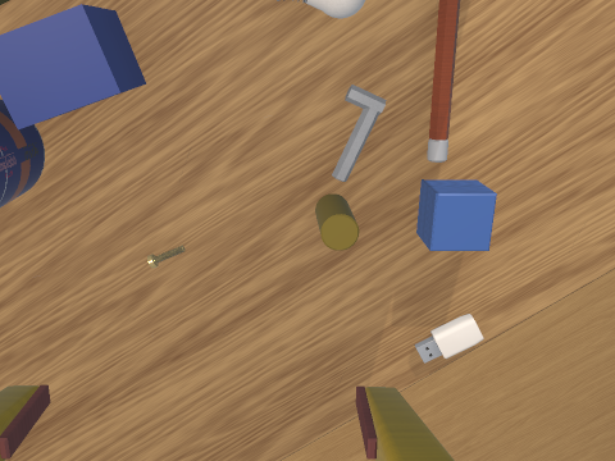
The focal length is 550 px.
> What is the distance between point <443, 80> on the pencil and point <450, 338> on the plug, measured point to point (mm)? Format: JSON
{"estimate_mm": 147}
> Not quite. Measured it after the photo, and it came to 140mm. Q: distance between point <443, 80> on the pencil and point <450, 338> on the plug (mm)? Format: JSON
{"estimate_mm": 140}
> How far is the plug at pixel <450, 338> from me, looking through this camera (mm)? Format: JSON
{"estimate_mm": 309}
